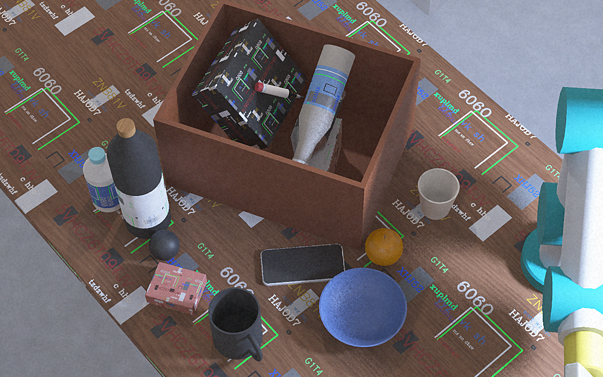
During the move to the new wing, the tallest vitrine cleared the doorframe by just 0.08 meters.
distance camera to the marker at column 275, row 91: 2.2 meters.
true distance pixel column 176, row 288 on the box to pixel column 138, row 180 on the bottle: 0.22 meters.
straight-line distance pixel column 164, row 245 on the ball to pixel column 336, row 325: 0.35 meters.
